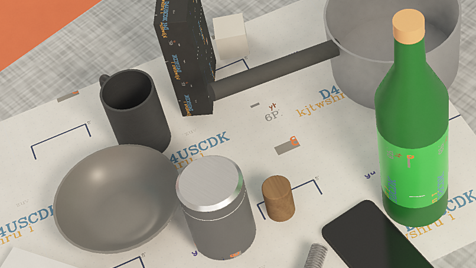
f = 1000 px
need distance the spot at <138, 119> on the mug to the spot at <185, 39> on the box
0.11m

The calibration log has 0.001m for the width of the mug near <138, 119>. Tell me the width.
It looks closer to 0.065m, so I'd double-check that 0.001m.

